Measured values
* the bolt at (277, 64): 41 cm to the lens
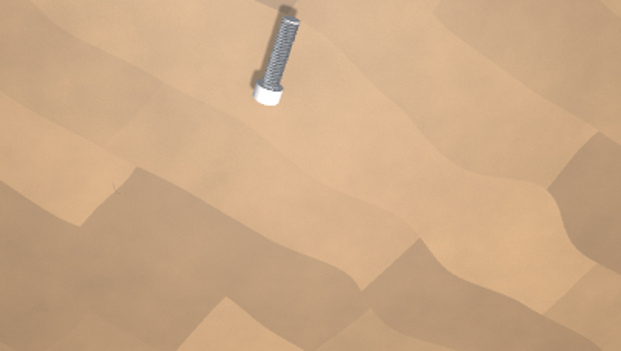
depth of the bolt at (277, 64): 41 cm
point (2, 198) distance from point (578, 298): 35.6 cm
